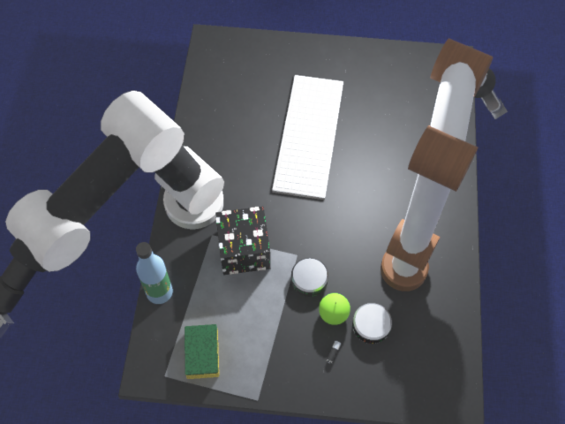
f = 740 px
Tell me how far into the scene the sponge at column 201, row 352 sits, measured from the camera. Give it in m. 1.6
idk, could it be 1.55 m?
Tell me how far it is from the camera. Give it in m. 1.6
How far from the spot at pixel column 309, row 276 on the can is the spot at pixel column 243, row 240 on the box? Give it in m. 0.17
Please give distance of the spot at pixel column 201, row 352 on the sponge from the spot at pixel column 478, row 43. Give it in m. 1.84
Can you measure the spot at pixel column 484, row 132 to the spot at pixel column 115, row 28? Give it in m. 1.46
